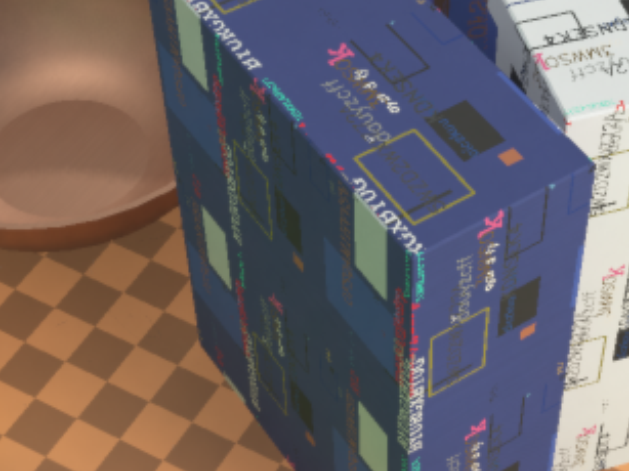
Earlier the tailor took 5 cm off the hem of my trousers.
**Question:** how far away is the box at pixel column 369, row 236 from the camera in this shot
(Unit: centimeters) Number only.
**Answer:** 45.7

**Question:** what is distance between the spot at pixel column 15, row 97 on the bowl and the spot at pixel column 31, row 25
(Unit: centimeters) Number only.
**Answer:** 3.5

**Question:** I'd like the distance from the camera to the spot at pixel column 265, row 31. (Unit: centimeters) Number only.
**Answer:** 49.6

